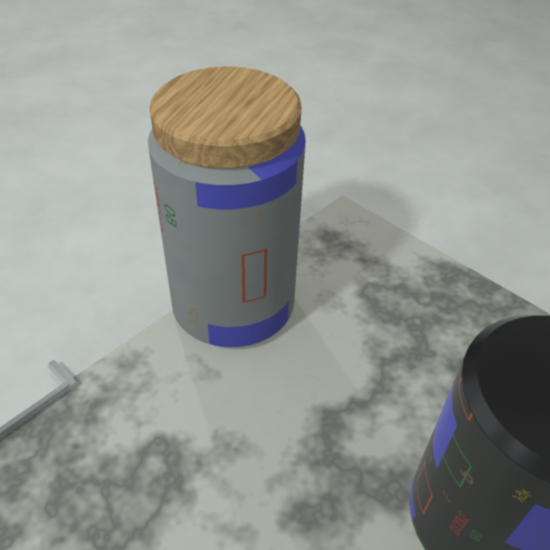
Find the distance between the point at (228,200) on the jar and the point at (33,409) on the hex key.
157 mm.
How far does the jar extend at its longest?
153 mm.
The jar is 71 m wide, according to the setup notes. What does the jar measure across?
71 m can't be right. It looks like about 71 mm.
